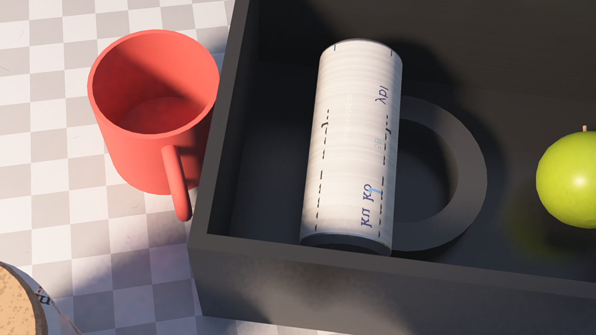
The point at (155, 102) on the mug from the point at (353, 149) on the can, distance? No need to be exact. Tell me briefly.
7 inches
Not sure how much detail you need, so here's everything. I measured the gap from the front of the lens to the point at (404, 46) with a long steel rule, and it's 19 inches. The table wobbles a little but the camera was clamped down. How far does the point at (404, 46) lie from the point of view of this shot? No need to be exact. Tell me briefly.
19 inches from the camera.
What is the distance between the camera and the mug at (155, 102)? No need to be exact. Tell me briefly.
The depth is 19 inches.
